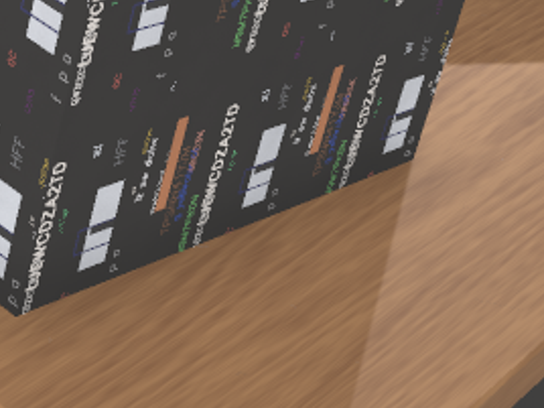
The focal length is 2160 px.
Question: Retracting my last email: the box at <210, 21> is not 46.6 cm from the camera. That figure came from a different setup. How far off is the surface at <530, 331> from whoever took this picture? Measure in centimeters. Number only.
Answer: 101.6

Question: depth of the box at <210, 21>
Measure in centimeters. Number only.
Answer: 91.7

